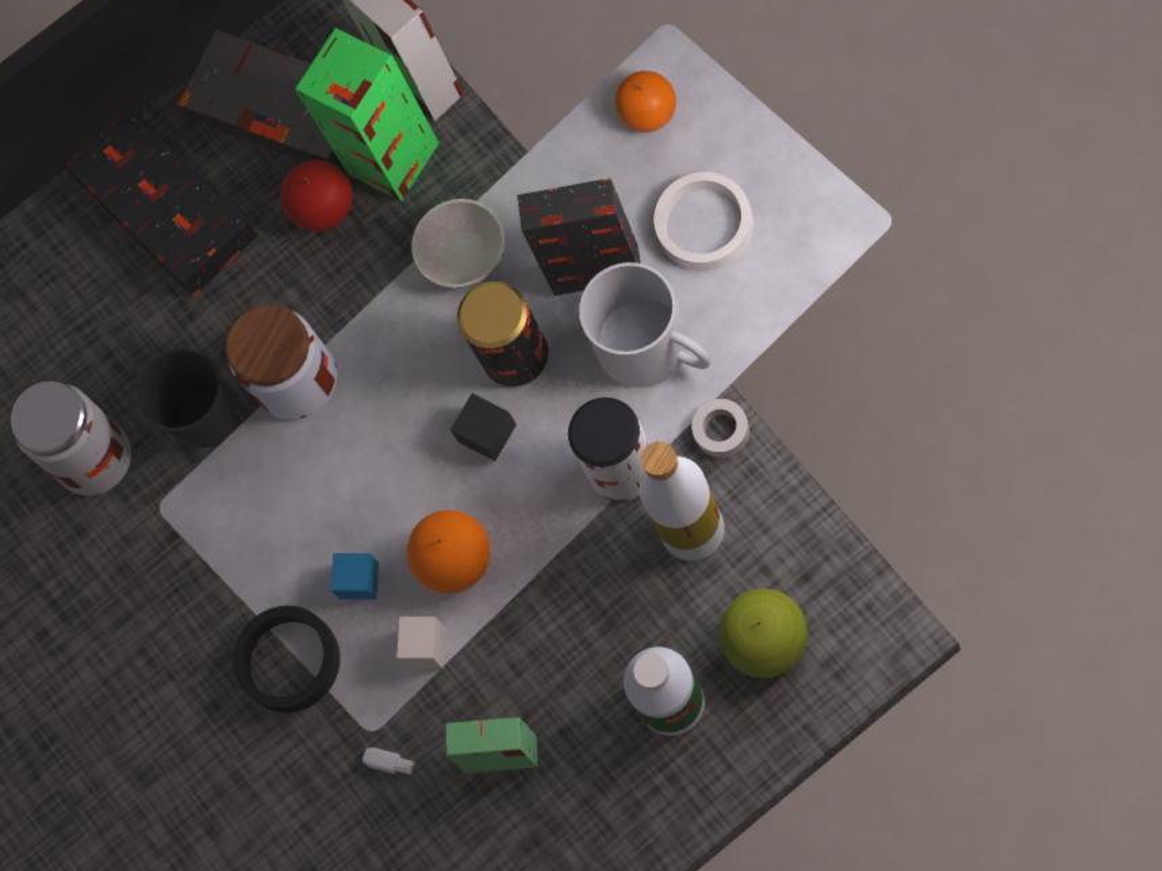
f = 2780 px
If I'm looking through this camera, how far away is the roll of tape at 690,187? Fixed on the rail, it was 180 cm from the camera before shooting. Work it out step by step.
Distance = 180.0 cm (given)
There's nothing to calculate: the depth is 180.0 cm.
